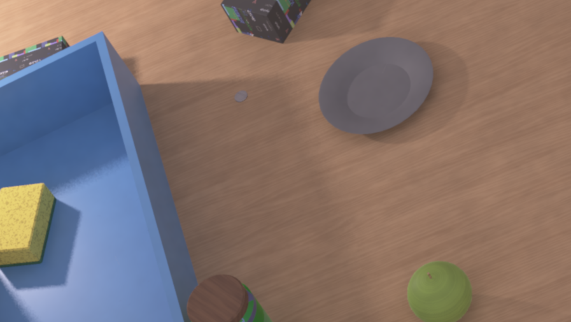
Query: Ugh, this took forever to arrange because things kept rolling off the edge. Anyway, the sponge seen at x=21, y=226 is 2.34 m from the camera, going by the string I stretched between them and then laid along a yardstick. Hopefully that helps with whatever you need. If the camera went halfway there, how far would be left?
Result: 1.17 m.
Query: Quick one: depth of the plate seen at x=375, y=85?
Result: 2.31 m.
